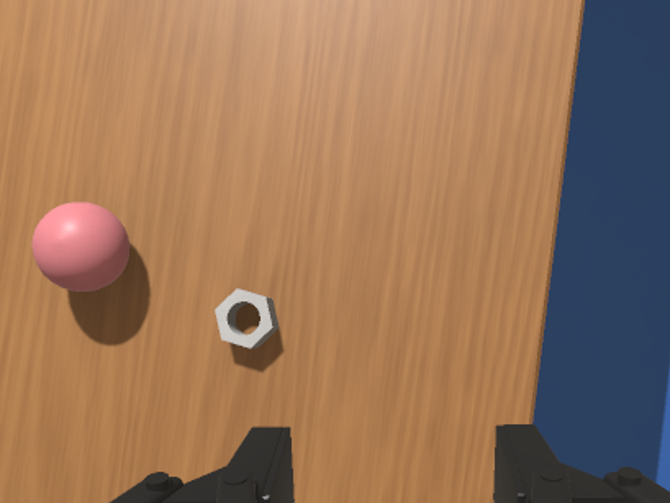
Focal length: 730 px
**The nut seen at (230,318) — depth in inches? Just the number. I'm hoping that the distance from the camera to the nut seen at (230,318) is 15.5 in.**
14.1

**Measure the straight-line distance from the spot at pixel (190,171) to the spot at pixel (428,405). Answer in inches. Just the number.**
6.6

